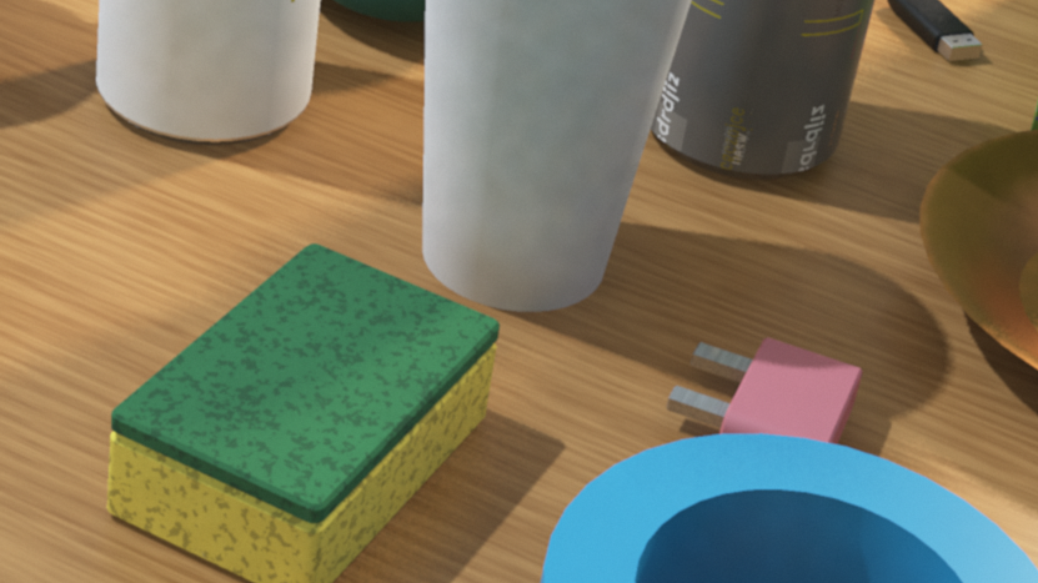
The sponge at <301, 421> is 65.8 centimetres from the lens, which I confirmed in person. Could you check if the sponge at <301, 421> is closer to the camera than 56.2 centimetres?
No.
